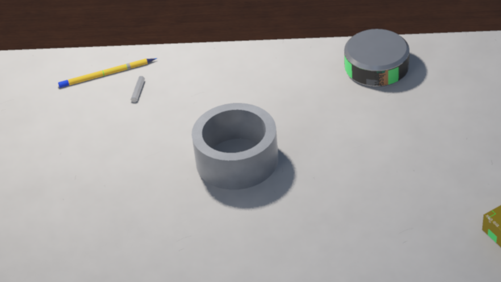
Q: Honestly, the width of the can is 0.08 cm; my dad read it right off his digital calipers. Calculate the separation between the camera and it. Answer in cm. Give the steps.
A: 0.08 cm can't be right, so I'll go by the picture.
True span ≈ 8.3 cm
Opposite edges: (344, 57), (409, 57)
Apparent span = 409 − 344 = 65 px
Focal length ≈ 1100 px
Distance = focal length × true span ÷ apparent span = 1100 × 8.3 ÷ 65 = 140.5 cm
